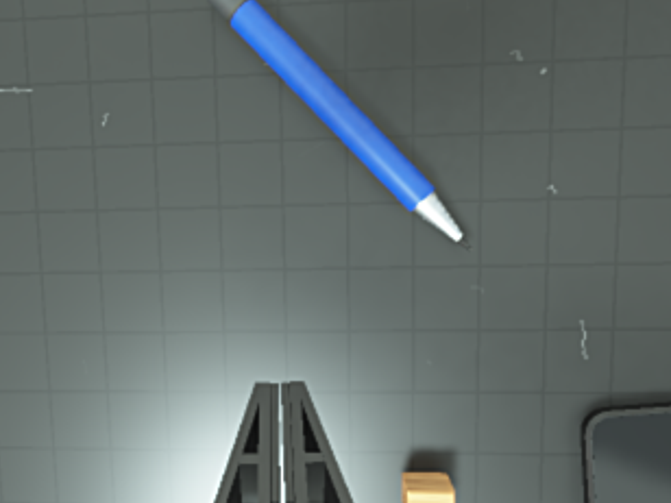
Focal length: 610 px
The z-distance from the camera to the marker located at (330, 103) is 24.1 centimeters.
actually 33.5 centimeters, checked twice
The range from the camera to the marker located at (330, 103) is 33.5 centimeters.
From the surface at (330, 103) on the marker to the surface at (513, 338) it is 17.1 centimeters.
